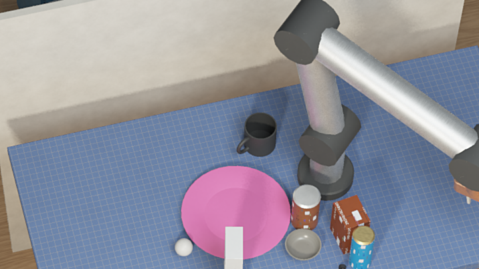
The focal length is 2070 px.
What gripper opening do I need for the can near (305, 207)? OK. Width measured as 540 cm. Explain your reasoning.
540 cm can't be right, so I'll go by the picture.
Depth ≈ 493.4 cm
Edges: (292, 206), (319, 208)
Apparent span = √((319 − 292)² + (208 − 206)²) = 27 px
Physical span = depth × apparent span ÷ focal length = 493.4 × 27 ÷ 2070 = 6.4 cm
